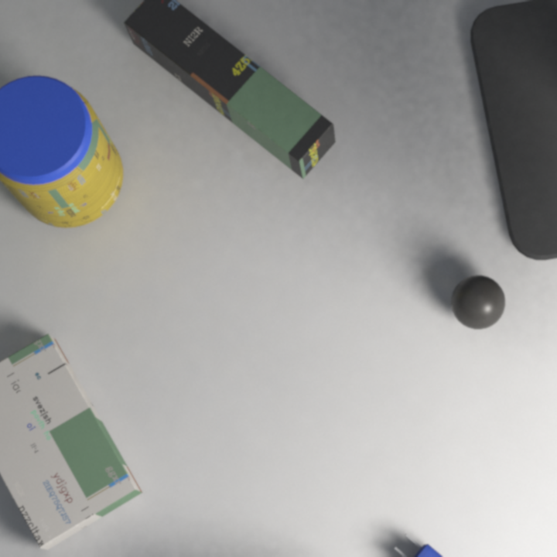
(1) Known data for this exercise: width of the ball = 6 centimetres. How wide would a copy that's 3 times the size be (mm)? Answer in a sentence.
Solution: That would be 180 mm.
